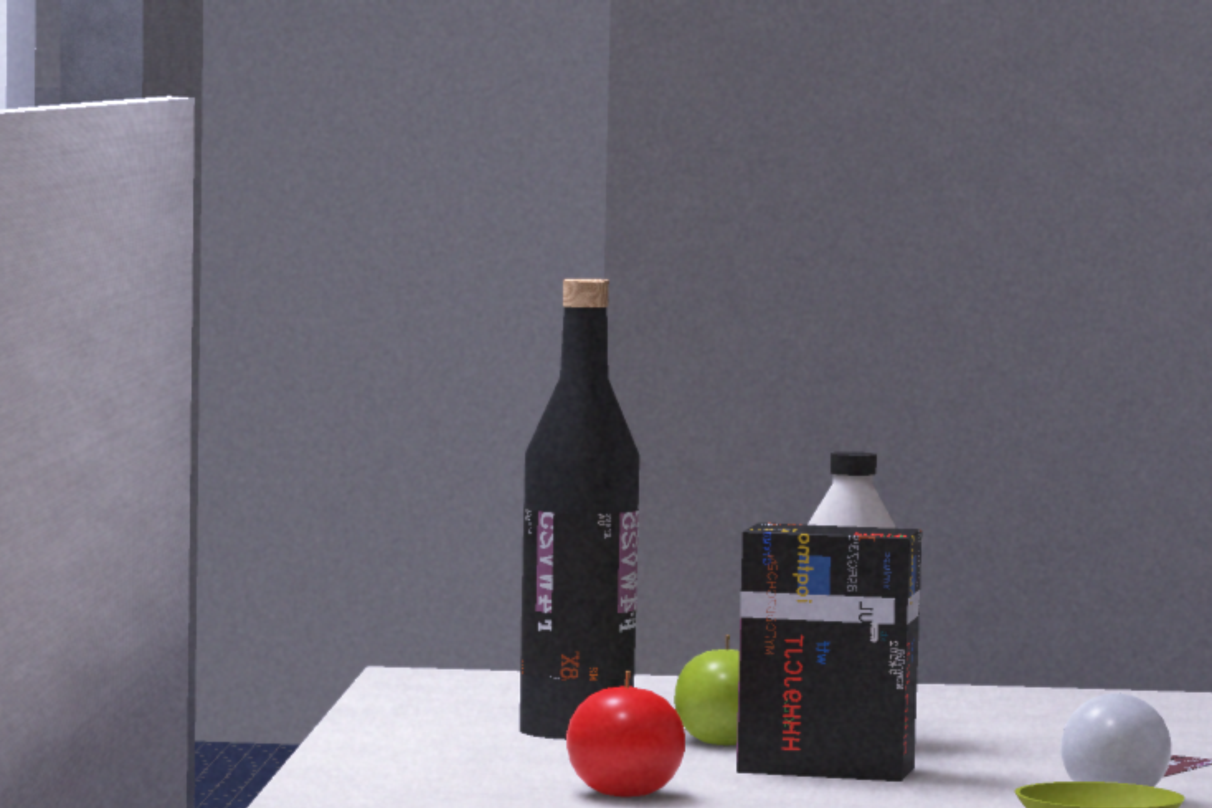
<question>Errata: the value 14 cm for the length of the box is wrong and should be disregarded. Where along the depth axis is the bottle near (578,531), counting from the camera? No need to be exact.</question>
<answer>308 cm.</answer>
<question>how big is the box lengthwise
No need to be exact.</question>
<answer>16 cm.</answer>
